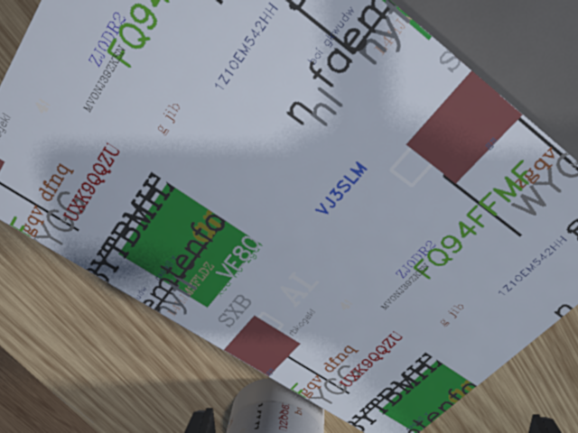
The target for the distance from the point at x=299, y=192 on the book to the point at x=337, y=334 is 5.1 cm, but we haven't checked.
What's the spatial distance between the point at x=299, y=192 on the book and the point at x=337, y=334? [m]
0.059 meters
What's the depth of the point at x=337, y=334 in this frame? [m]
0.197 meters
